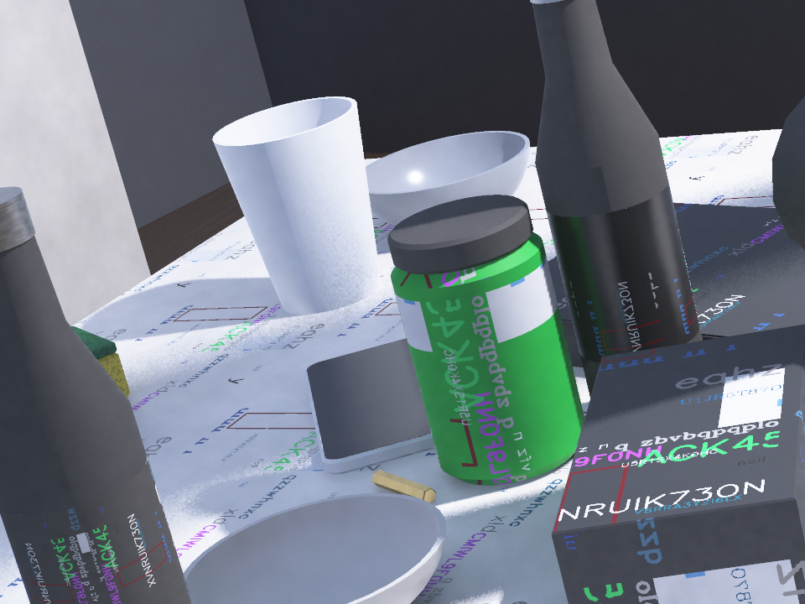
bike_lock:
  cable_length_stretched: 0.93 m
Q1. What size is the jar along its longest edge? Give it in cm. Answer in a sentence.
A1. I'd say 13.7 cm.

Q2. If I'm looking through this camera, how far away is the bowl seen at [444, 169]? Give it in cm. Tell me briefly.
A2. Roughly 154 cm from the viewpoint.

